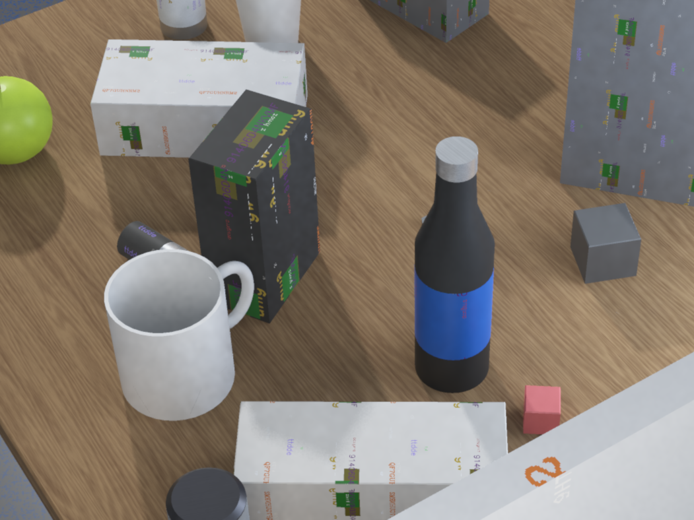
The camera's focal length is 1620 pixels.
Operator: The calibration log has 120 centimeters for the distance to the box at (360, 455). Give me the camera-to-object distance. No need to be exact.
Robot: 120 centimeters.
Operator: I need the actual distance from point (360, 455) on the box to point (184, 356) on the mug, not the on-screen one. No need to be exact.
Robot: Approximately 16 centimeters.
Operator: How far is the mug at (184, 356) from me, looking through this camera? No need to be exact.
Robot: Approximately 126 centimeters.
